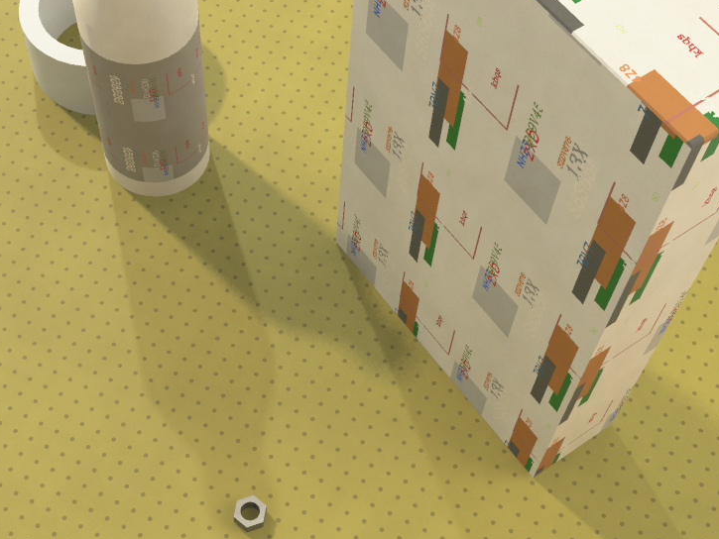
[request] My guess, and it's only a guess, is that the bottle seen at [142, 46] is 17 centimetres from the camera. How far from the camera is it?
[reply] Approximately 64.7 centimetres
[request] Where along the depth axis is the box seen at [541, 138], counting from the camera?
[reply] Approximately 50 centimetres
